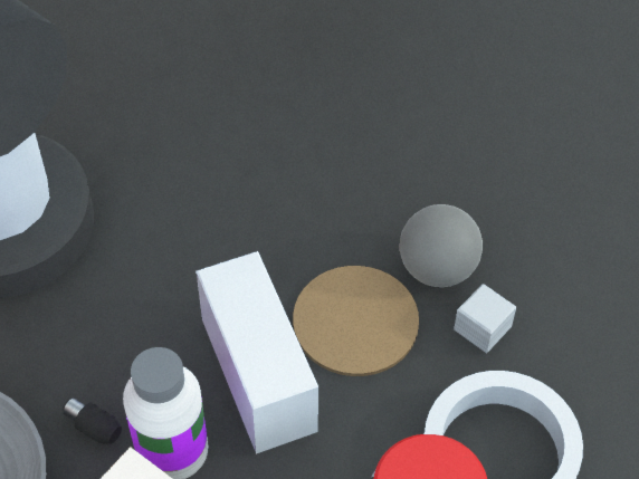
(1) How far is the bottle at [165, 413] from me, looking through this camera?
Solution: 75.4 cm
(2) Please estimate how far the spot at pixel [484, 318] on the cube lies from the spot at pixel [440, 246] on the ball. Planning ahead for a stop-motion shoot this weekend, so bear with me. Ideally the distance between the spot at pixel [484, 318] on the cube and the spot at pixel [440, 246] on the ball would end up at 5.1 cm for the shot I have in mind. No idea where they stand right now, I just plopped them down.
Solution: 5.6 cm
